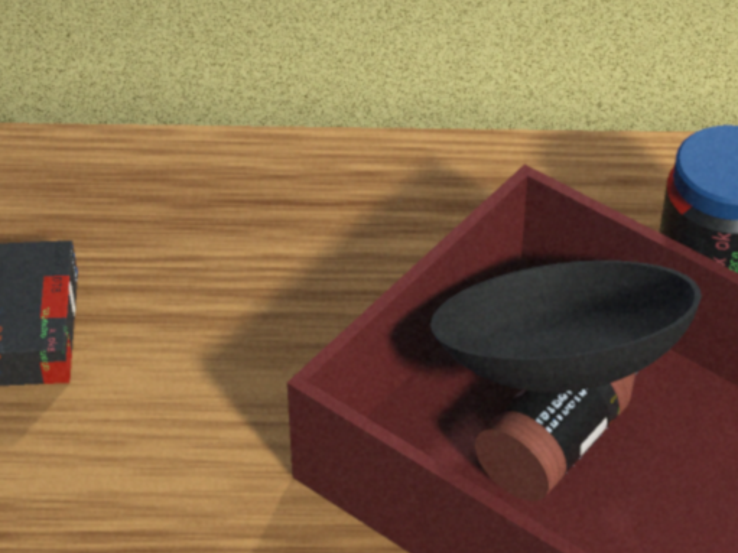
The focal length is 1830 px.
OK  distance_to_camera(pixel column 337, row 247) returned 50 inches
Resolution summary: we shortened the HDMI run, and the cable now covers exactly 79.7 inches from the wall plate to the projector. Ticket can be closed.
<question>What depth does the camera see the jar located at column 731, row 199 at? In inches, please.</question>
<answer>That's 44.1 inches.</answer>
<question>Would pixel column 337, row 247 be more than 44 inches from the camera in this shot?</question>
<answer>Yes.</answer>
